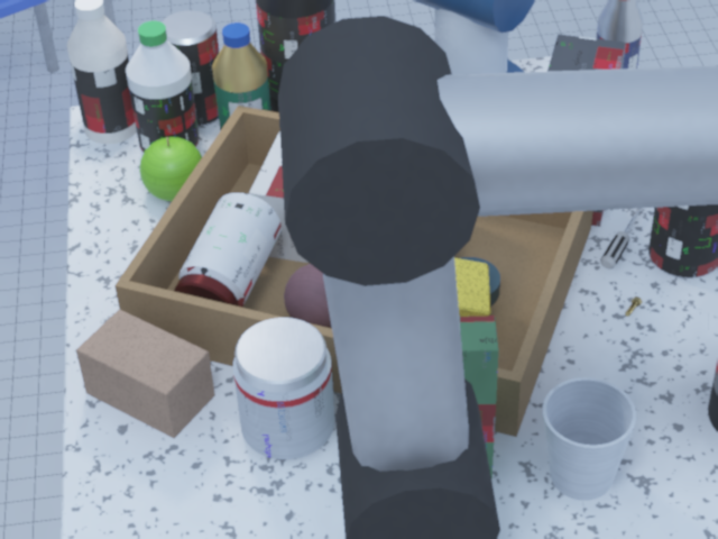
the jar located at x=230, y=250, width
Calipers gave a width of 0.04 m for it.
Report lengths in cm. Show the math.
Physical span = 4.0 cm (as stated)
So the width is 4.0 cm.
